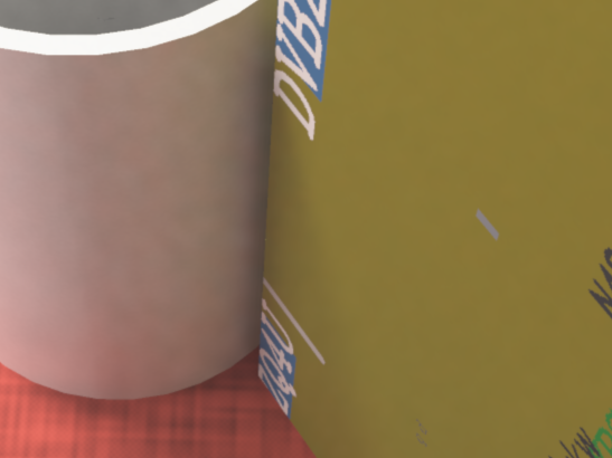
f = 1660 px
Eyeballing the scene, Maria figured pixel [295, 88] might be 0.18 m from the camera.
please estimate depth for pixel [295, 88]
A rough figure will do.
0.21 m

